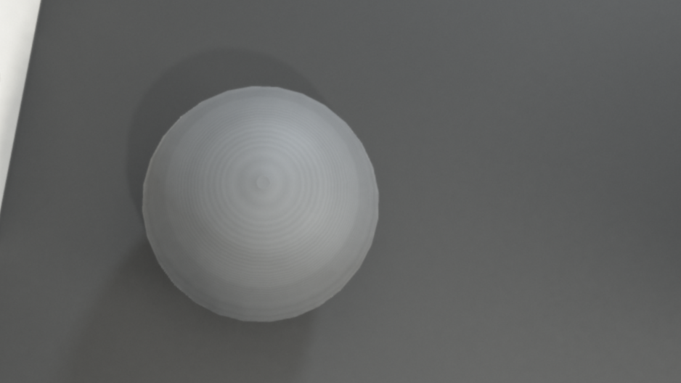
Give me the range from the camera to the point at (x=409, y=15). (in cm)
It's about 24.9 cm away.
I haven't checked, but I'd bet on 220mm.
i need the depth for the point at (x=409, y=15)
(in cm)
24.9 cm, roughly.
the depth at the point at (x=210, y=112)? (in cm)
Roughly 20.9 cm.
